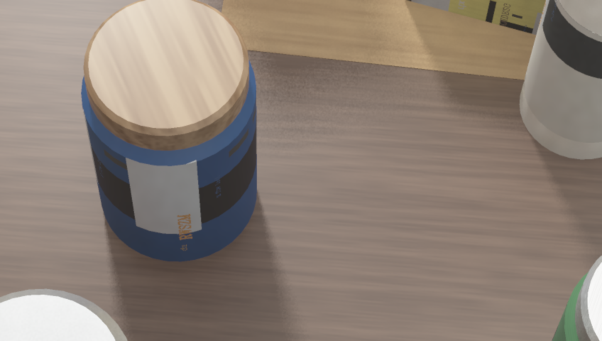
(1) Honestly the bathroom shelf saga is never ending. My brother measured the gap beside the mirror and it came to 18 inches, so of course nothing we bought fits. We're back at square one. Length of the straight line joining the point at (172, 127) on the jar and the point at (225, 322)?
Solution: about 4.5 inches
